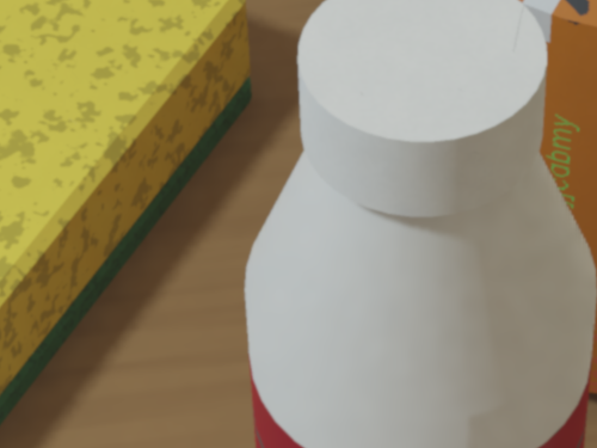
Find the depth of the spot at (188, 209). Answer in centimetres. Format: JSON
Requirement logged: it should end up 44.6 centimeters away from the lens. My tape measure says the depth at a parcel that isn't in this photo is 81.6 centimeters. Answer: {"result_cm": 47.2}
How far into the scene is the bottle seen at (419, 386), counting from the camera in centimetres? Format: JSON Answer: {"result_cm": 31.5}
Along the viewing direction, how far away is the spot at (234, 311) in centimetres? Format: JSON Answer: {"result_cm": 45.5}
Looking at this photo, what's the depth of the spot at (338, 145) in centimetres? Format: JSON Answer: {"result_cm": 29.8}
